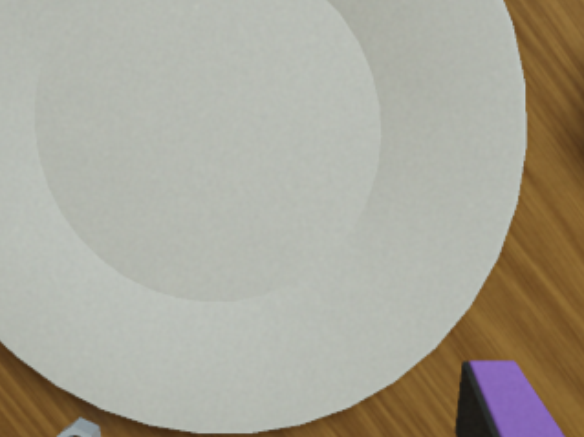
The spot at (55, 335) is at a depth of 31.8 cm.
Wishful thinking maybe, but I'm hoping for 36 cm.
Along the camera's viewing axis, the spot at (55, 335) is 31.8 cm out.
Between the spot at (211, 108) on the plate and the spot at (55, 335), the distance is 11.3 cm.
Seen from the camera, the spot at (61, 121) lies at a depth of 30.8 cm.
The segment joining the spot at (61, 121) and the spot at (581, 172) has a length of 20.1 cm.
